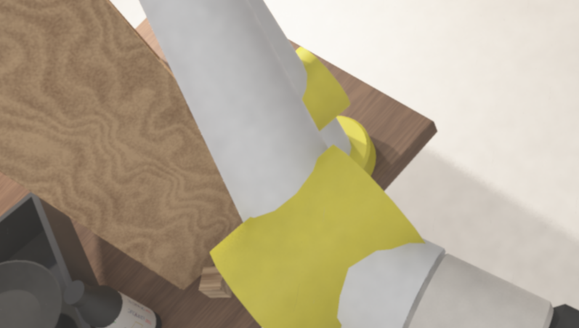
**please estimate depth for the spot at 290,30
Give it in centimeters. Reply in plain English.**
The camera sees the spot at 290,30 at a depth of 201.5 cm.

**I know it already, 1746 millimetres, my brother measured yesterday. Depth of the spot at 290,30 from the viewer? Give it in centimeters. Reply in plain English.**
The distance from the camera to the spot at 290,30 is 174.6 cm.

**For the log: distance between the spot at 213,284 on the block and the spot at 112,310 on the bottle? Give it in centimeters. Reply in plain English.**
The direct distance between the spot at 213,284 on the block and the spot at 112,310 on the bottle works out to 11.4 cm.

